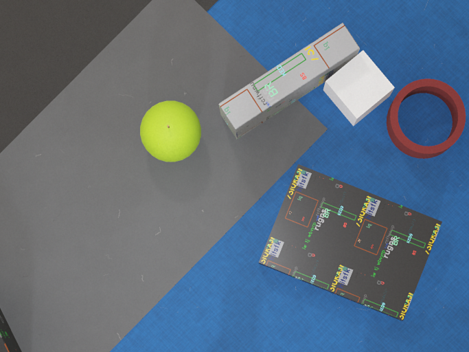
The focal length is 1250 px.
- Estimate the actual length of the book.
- 0.2 meters
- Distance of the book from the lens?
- 1.58 meters
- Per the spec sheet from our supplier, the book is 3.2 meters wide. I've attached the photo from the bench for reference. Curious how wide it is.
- That 3.2 meters doesn't fit this picture. I'd estimate 0.13 meters.
